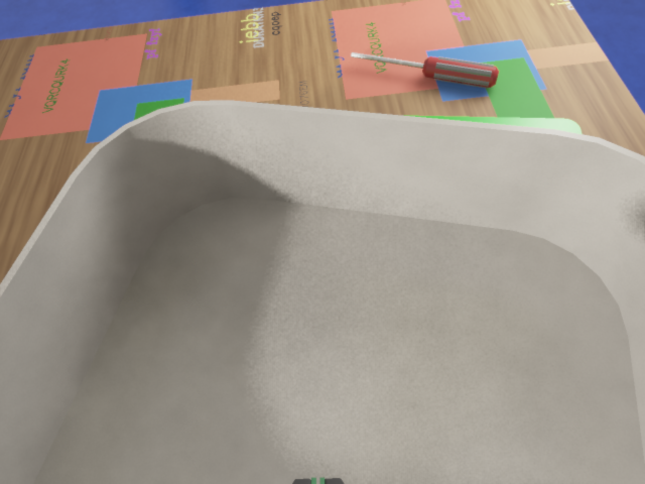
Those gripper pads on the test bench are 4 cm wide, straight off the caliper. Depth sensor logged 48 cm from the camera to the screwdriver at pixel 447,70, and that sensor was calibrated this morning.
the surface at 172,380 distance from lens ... 34 cm
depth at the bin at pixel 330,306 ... 36 cm
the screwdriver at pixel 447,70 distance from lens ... 48 cm
